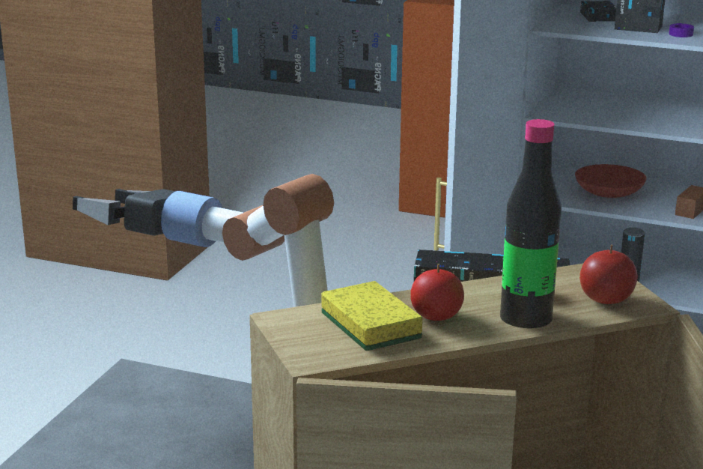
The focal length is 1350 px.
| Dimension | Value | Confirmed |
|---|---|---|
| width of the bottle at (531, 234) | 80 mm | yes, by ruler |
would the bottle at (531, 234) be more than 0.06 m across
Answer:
Yep.
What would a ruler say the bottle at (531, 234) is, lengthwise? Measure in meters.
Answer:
0.33 m.
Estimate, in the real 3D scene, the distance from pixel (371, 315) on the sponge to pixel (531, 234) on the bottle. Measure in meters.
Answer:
0.27 m.
